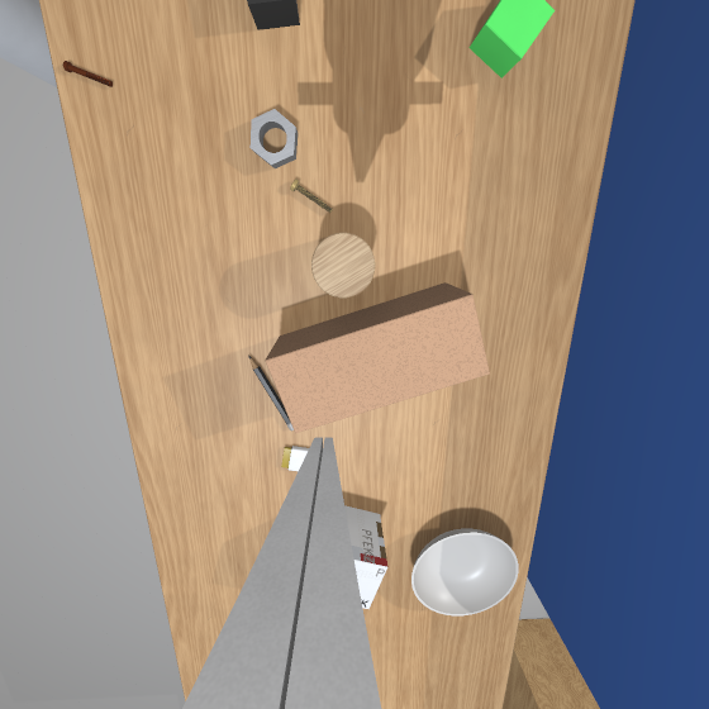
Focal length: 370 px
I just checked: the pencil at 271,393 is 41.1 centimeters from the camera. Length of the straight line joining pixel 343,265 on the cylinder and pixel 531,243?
20.8 centimeters

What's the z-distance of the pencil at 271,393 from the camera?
41.1 centimeters

